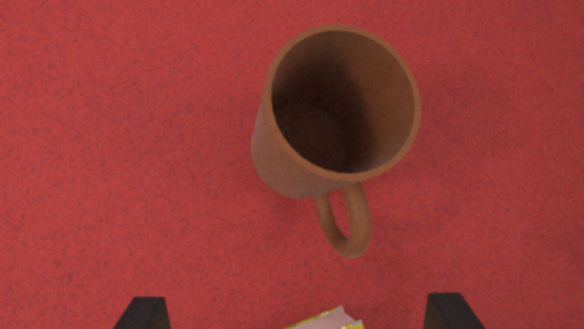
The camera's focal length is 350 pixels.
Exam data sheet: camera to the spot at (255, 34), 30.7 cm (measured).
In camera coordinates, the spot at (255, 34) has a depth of 30.7 cm.
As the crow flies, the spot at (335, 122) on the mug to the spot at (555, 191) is 22.4 cm.
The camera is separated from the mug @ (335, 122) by 30 cm.
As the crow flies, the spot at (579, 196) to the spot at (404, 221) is 18.4 cm.
